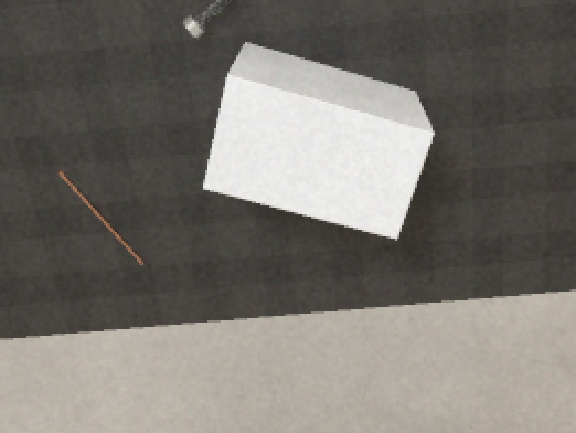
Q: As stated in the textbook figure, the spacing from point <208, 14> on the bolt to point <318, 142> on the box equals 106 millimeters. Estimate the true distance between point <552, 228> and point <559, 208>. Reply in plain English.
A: I get 13 millimeters.
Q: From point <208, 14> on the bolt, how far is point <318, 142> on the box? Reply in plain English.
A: It comes to 106 millimeters.
